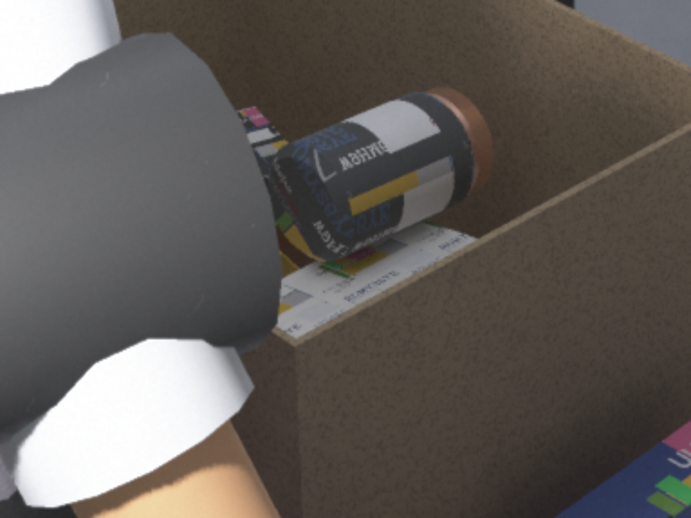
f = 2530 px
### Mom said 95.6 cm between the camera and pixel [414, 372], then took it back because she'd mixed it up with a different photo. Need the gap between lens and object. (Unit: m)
Roughly 1.173 m

